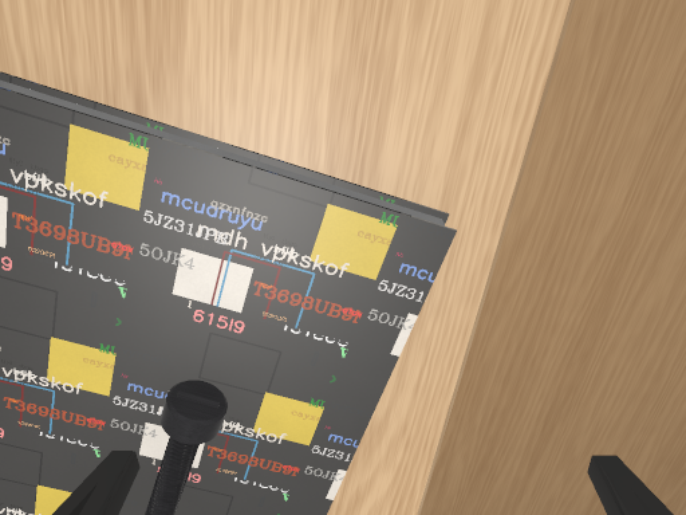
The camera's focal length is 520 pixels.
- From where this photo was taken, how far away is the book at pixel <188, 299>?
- 15.7 cm from the camera.
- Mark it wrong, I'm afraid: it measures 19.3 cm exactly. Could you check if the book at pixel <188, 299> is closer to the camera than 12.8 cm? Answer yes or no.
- no
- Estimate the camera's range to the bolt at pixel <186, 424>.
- The depth is 18.9 cm.
